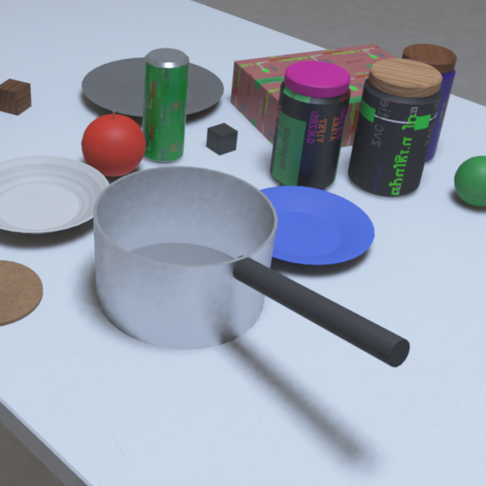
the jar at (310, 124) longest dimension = 14.5 cm
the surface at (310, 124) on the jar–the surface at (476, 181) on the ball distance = 19.7 cm
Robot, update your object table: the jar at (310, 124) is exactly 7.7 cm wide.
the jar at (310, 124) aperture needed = 7.7 cm
